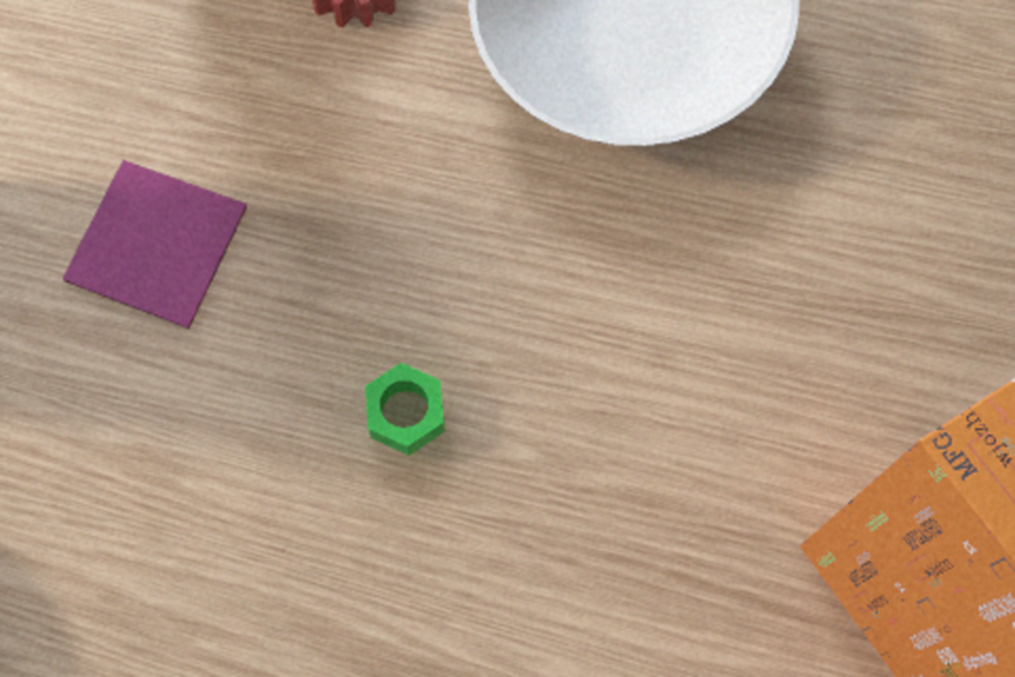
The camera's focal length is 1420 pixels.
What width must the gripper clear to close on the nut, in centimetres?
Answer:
roughly 3.1cm
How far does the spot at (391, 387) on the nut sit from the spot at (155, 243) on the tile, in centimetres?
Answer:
roughly 13.1cm
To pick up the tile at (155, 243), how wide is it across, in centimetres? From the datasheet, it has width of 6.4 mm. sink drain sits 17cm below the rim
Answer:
It looks closer to 6.4cm, so I'd double-check that 6.4 mm.
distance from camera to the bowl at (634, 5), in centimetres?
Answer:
roughly 67cm
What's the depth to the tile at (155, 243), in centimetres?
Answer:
roughly 65.1cm
